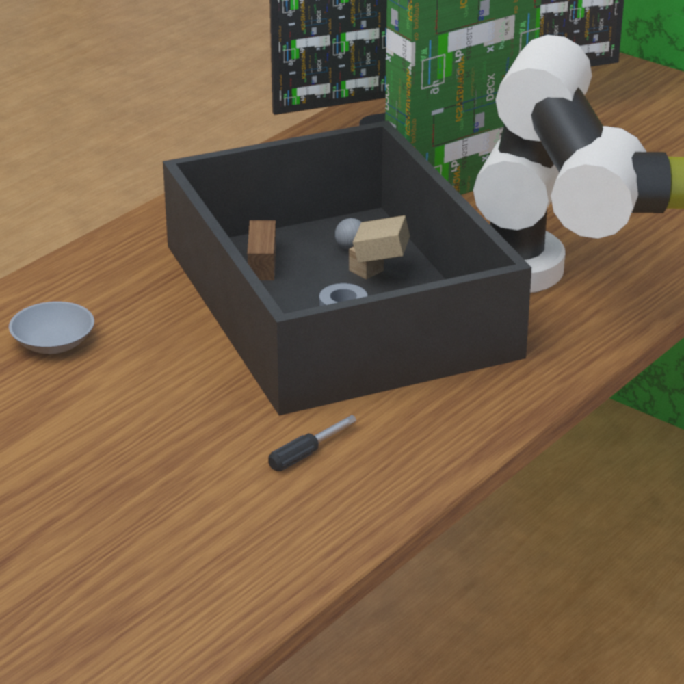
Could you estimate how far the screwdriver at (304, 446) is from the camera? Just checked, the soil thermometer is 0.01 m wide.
1.89 m
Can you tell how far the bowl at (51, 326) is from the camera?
2.11 m
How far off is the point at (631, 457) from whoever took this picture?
2.96 m
